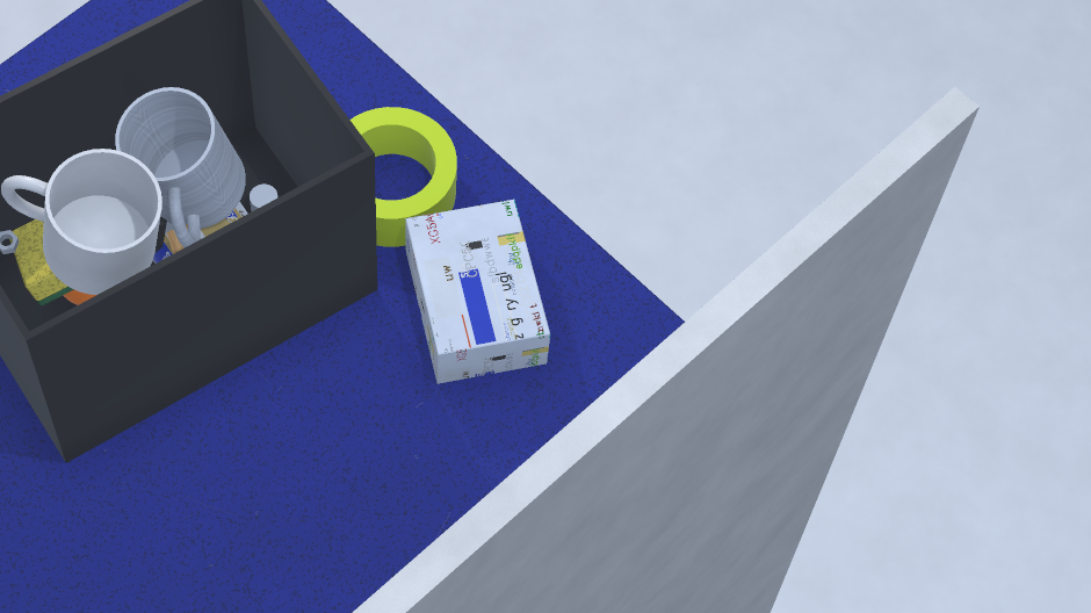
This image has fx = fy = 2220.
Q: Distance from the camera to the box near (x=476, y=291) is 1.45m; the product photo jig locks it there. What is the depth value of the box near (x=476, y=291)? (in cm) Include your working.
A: Depth ~ 145.0 cm (from the question)
There's nothing to calculate: the depth is 145.0 cm.
